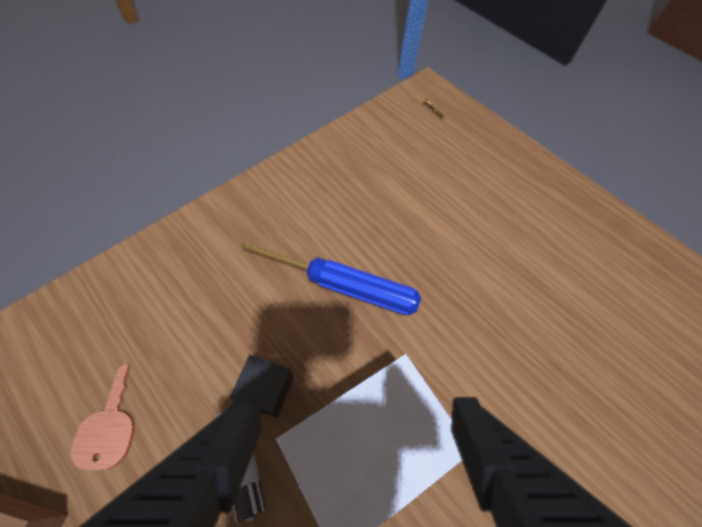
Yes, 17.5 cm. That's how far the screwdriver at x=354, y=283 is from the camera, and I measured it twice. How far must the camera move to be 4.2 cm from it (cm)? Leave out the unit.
13.3
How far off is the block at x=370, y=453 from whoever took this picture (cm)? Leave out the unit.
12.5
